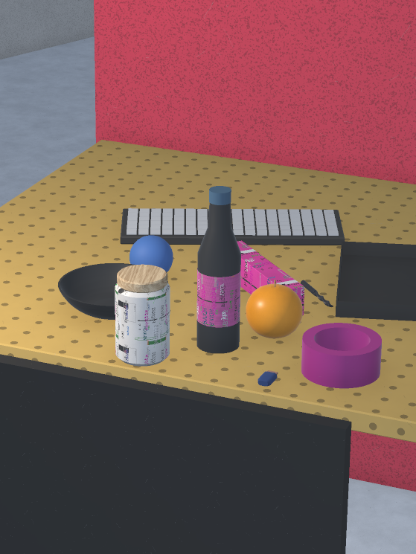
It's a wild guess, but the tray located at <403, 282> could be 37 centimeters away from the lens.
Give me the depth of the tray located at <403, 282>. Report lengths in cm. 272 centimeters
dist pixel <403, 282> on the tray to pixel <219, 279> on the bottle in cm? 40 centimeters
